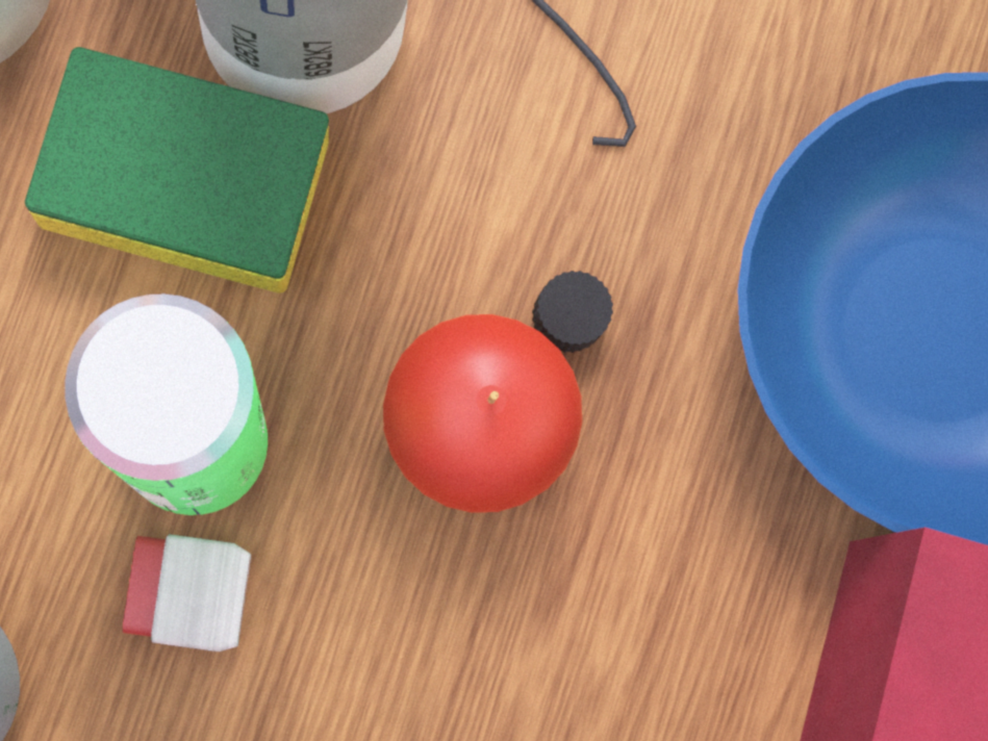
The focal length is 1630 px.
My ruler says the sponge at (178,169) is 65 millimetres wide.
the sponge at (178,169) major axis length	95 millimetres.
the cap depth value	573 millimetres.
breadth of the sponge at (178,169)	65 millimetres.
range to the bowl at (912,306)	586 millimetres.
